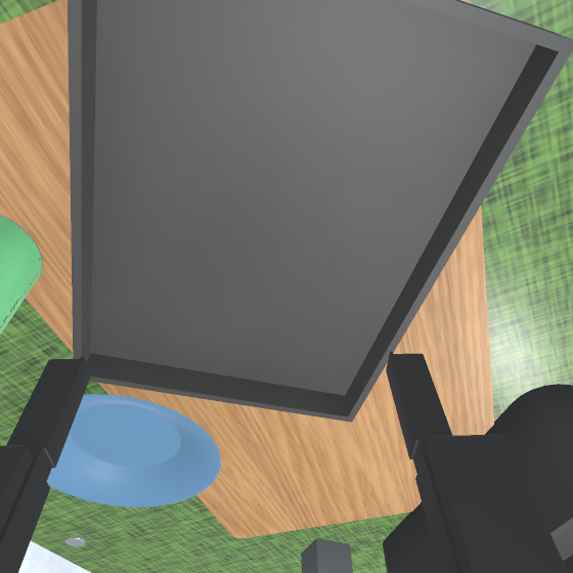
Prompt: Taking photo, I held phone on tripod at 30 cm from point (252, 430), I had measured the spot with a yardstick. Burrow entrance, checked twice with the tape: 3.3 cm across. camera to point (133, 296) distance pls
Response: 22.6 cm from the camera.

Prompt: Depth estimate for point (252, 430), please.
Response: 30 cm.

